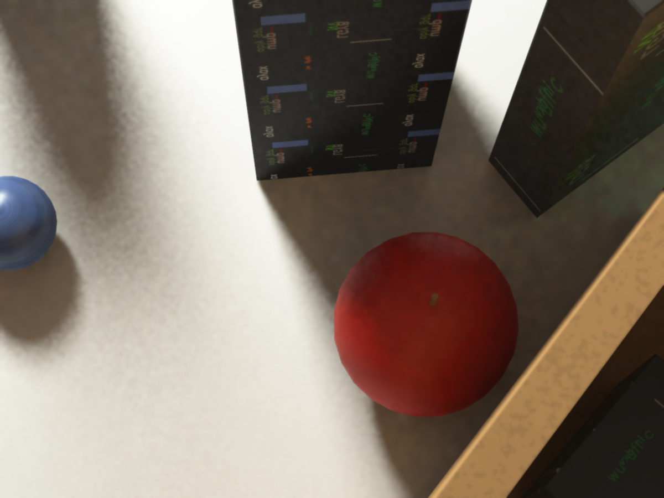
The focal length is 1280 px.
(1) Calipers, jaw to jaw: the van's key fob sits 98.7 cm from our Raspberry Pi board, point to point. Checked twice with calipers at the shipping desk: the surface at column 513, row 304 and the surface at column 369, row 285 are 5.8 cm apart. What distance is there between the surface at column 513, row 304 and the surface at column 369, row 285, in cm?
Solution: 5.8 cm
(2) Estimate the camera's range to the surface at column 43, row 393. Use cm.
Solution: 53.4 cm
